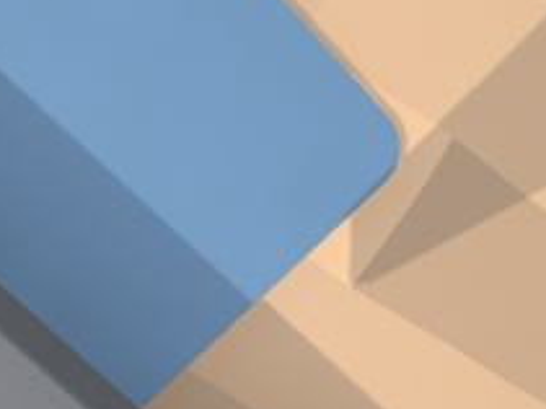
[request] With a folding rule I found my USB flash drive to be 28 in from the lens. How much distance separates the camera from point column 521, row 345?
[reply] roughly 9.1 in
